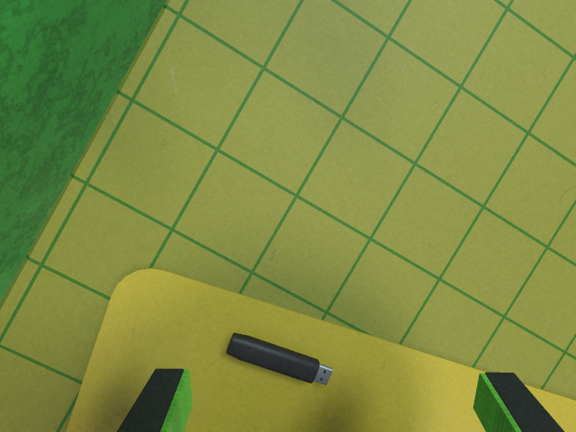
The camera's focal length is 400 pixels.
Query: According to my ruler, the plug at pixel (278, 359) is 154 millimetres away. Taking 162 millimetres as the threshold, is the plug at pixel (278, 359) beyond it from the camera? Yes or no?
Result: no
